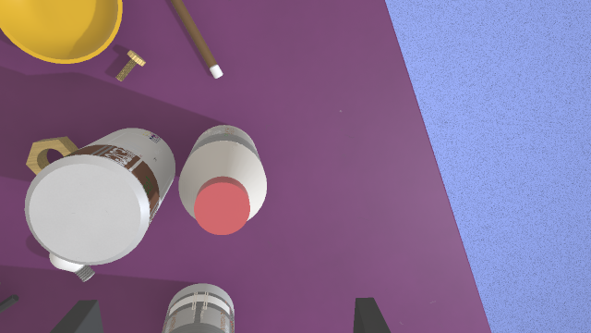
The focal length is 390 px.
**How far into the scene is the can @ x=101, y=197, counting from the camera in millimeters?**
216 mm

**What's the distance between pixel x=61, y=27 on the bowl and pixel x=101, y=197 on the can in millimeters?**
165 mm

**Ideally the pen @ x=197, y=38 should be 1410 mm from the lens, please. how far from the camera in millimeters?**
312 mm

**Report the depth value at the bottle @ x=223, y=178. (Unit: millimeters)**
214 mm

